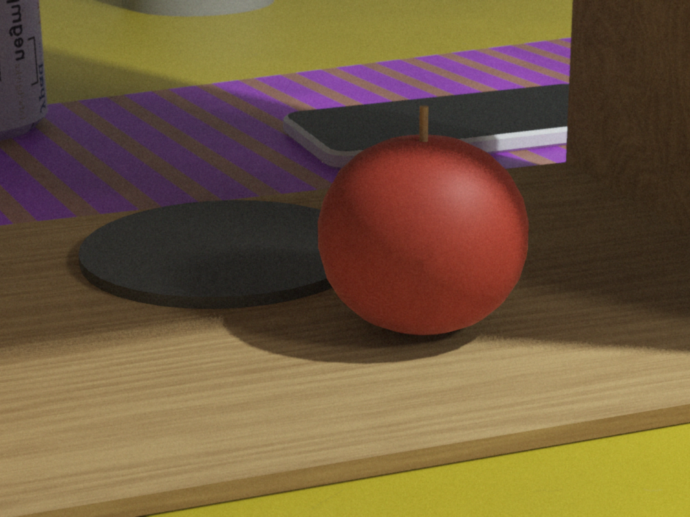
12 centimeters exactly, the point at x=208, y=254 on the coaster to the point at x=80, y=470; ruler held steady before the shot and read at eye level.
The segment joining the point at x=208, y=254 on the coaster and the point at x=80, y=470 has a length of 12 centimeters.
